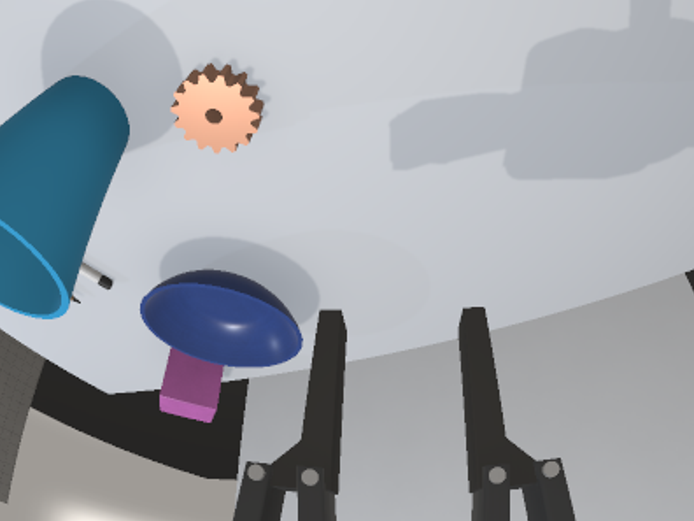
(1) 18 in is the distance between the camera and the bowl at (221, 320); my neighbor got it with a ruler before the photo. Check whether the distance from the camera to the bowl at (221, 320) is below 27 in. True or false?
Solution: true
